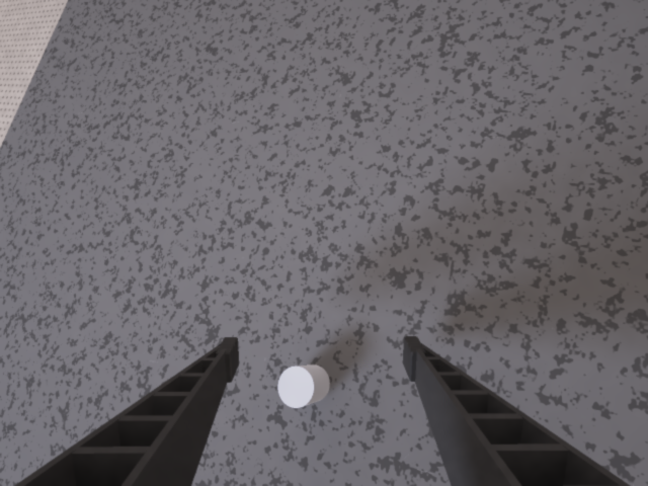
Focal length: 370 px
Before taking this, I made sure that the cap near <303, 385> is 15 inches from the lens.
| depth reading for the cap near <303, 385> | 15 inches |
